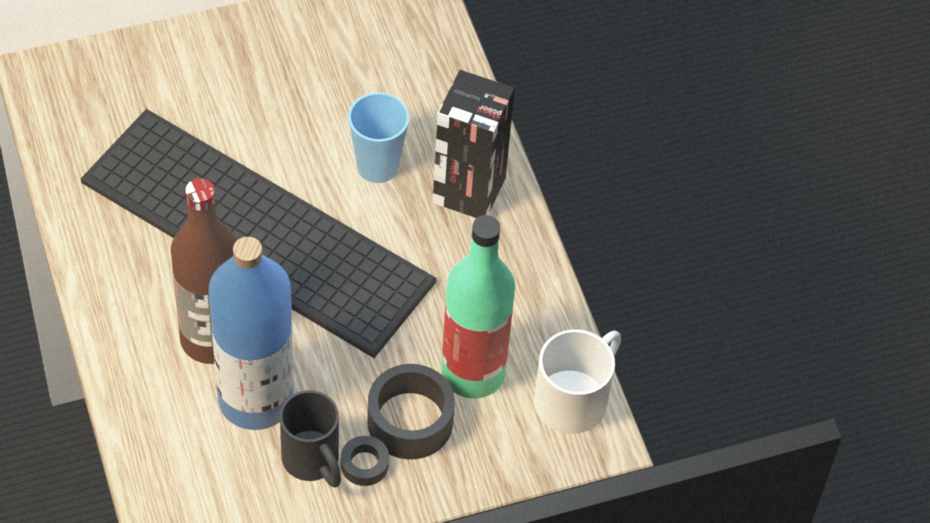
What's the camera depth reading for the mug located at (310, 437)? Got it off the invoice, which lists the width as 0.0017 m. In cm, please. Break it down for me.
0.0017 m can't be right, so I'll go by the picture.
Real span ≈ 6.4 cm
Opposite edges: (280, 440), (338, 438)
Span in the image = sqrt((338 - 280)^2 + (440 - 438)^2) = 58 px
Focal length ≈ 2450 px
Depth = focal length * real span / span in the image = 2450 * 6.4 / 58 = 270.3 cm
